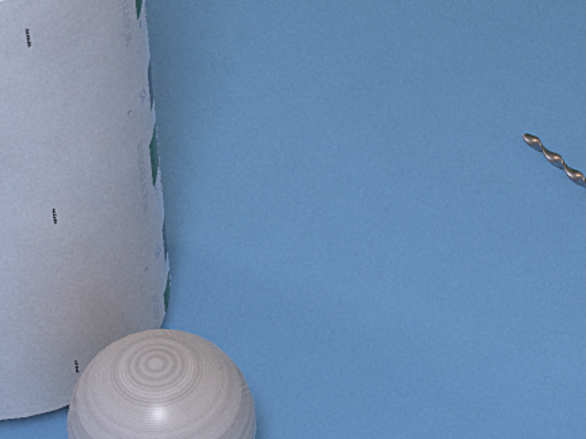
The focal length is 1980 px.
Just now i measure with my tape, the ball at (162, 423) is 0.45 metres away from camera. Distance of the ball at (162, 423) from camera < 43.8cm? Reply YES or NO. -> NO
